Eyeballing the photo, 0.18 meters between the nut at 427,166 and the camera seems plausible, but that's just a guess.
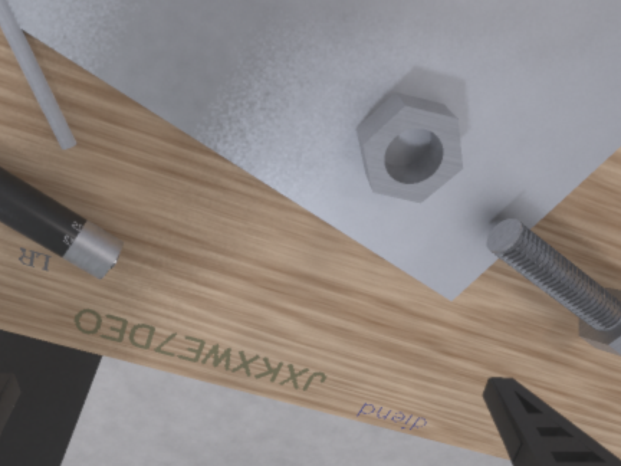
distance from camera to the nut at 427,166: 0.199 meters.
